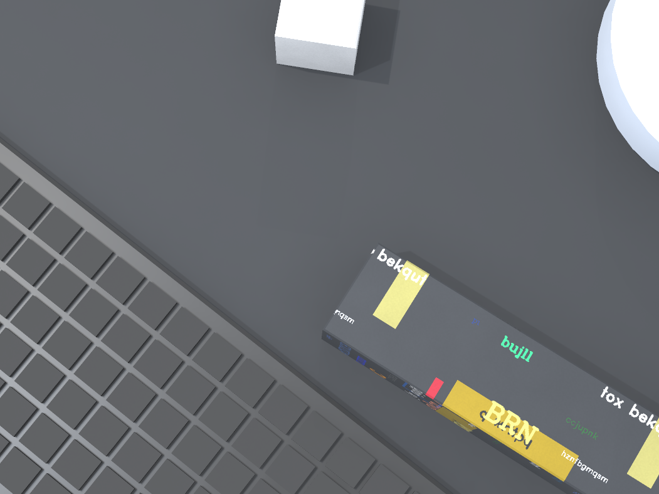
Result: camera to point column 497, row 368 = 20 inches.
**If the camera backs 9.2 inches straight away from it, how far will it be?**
29.2 inches.

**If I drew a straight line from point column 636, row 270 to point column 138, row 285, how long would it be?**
9.1 inches.

